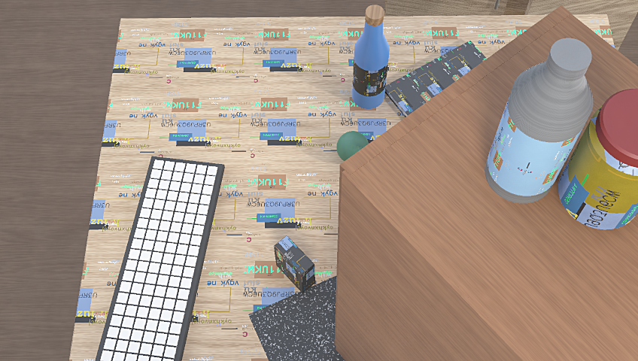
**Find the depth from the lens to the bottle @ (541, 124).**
About 0.61 meters

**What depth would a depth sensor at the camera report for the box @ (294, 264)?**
About 1.211 meters

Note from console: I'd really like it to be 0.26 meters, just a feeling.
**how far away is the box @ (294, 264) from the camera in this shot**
About 1.211 meters

